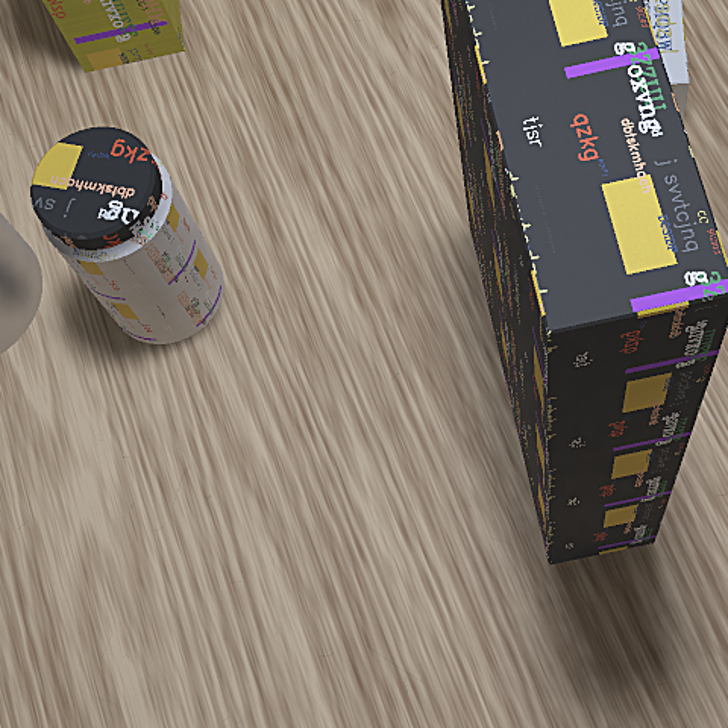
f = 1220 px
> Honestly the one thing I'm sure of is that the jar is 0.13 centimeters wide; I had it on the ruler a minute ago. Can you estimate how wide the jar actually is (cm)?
Roughly 6.3 centimeters. The 0.13 centimeters figure must have the wrong number or unit.
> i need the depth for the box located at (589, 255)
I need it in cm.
33.7 centimeters
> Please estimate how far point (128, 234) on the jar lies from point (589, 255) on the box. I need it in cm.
28.6 centimeters
